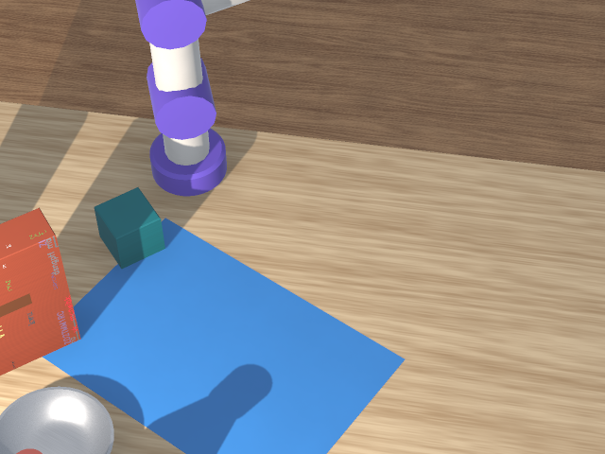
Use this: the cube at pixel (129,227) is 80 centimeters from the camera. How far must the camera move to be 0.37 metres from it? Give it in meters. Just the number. 0.43
